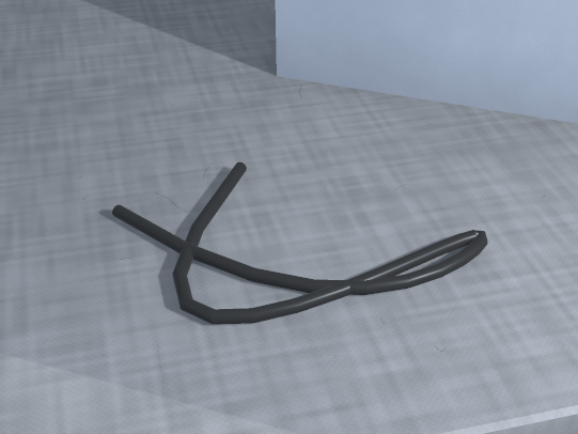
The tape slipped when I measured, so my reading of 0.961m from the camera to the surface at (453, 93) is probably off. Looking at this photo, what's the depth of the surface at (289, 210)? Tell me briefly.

It's about 0.406m away.

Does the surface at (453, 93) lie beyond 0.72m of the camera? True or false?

False.

